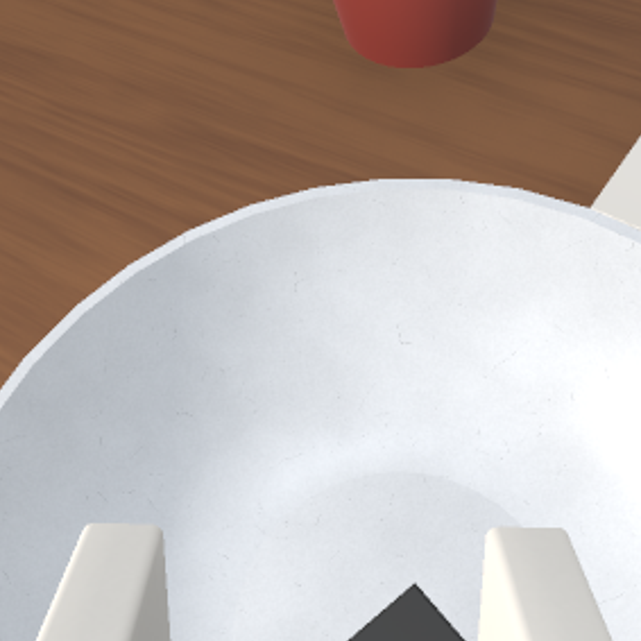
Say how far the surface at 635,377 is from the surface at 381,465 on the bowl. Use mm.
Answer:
61
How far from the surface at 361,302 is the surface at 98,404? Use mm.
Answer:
66
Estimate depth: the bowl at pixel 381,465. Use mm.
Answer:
219
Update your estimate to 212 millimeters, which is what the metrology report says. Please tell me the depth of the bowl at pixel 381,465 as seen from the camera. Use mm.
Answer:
212
